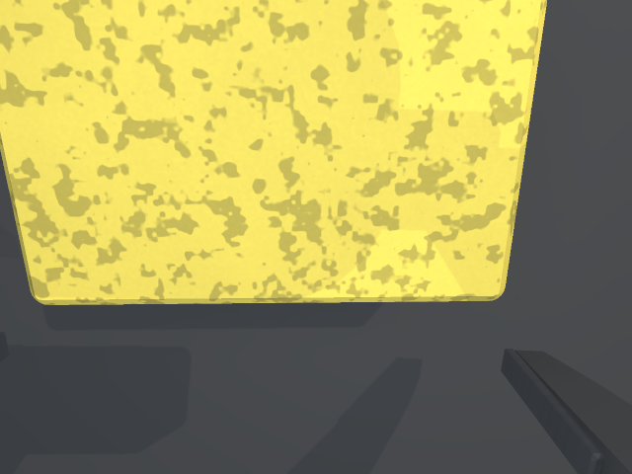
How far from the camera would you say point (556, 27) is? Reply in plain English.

Close to 4 inches.

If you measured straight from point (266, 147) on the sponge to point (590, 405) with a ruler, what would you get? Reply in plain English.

It comes to 2.8 inches.

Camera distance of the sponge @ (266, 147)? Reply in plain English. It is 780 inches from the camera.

780 inches can't be right. It looks like about 2.8 inches.

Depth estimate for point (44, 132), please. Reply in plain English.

Looks like 2.7 inches.

